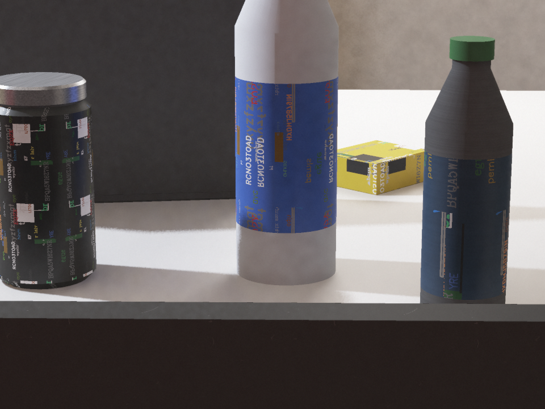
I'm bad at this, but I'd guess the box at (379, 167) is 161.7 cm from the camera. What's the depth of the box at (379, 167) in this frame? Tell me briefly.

The camera is 124.8 cm from the box at (379, 167).

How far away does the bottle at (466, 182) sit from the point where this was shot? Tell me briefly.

Roughly 89.3 cm.

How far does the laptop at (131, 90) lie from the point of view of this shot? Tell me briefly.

117.9 cm or so.

